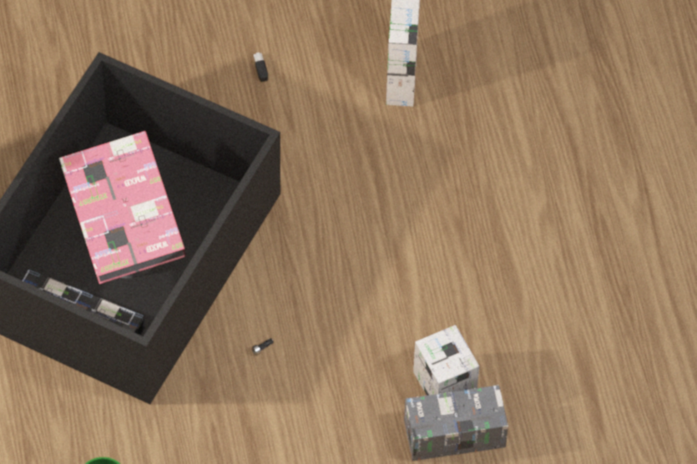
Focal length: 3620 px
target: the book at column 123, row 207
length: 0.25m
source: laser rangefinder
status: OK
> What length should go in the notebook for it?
0.25m
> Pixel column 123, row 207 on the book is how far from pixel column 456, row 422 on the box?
Around 0.73m
